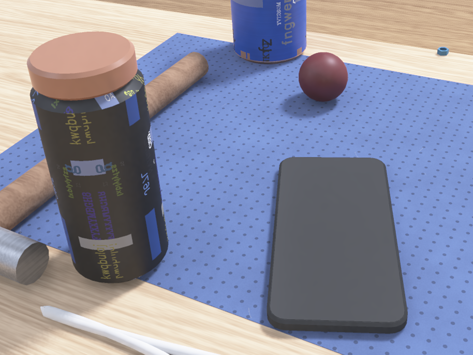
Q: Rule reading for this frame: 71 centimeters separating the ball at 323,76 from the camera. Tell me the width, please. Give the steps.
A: Distance from the camera = 71.0 cm (as stated)
Opposite edges: (298, 76), (348, 76)
Size in pixels = 348 − 298 = 50 px
Focal length ≈ 660 px
Real size = distance from the camera × size in pixels / focal length = 71.0 × 50 / 660 = 5.4 cm
